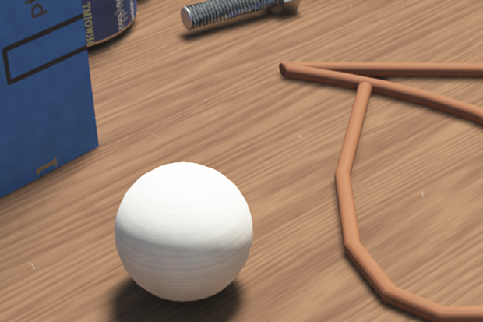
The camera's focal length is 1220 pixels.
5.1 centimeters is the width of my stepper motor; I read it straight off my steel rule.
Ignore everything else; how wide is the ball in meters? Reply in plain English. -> 0.039 metres wide.
